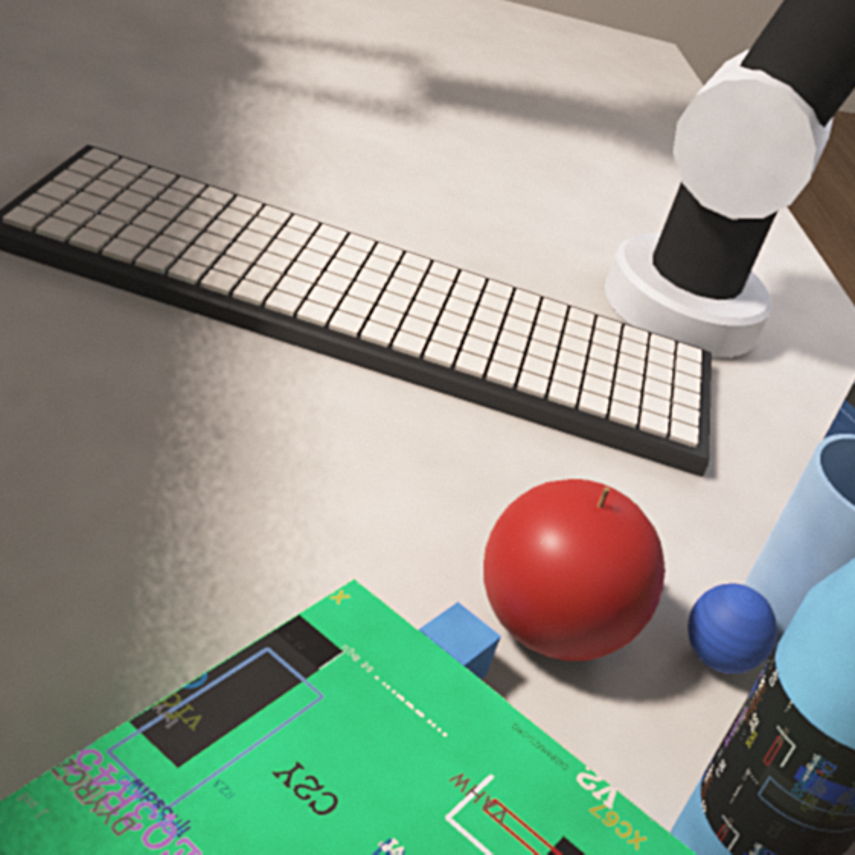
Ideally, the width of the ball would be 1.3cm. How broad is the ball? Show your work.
Distance ≈ 54.4 cm
Endpoints: (688, 627), (776, 627)
Apparent size = 776 - 688 = 88 px
Focal length ≈ 1160 px
Real size = distance * apparent size / focal length = 54.4 * 88 / 1160 = 4.1 cm
